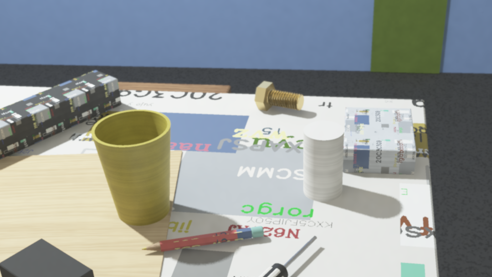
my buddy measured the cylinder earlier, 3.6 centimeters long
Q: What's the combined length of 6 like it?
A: 21.6 centimeters.
